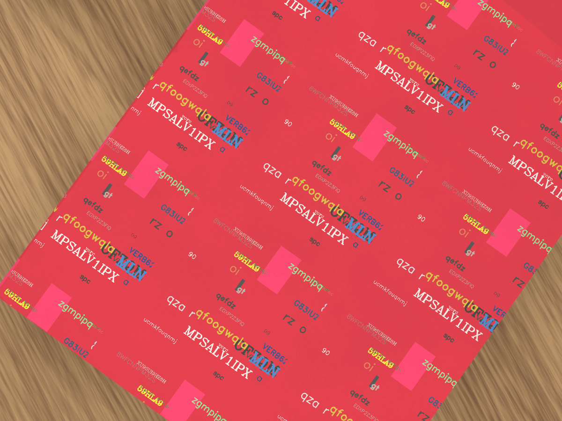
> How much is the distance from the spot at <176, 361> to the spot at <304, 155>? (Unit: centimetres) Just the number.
9.3
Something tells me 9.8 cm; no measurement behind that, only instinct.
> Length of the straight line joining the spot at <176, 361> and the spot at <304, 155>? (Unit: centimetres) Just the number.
9.3
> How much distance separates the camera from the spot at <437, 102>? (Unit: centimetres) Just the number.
51.4
